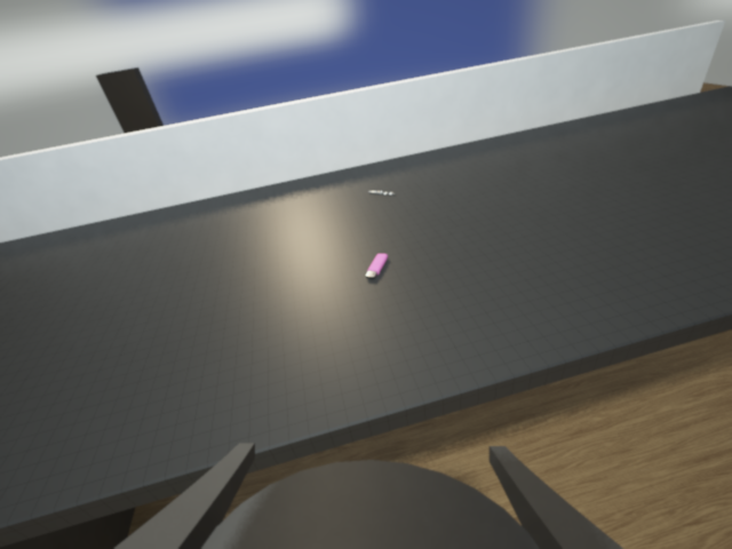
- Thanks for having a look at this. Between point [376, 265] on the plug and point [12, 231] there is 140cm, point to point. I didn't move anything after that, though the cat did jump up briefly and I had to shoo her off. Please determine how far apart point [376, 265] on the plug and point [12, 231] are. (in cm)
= 140
